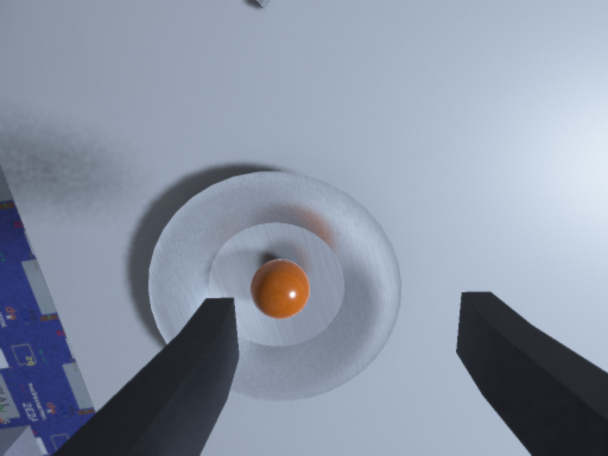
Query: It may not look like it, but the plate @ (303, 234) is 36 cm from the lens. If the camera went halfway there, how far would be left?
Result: Going by the figure you gave, it's 18 cm.
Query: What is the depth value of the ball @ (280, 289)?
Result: It's 32.1 cm away.
